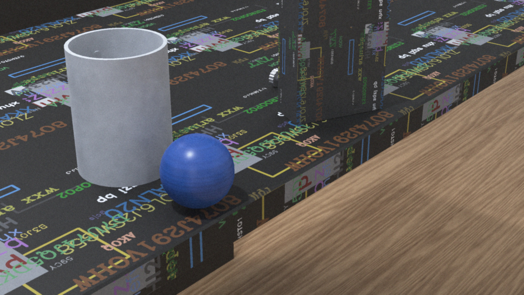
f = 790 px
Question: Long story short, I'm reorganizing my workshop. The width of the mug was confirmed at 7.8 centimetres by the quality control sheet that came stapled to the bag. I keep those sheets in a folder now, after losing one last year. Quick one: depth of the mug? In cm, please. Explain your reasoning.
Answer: Real size ≈ 7.8 cm (your figure)
Edges: (71, 110), (170, 104)
Apparent size = √((170 - 71)² + (110 - 104)²) = 99 px
Distance from the camera = focal length · real size / apparent size = 790 · 7.8 / 99 = 62.2 cm
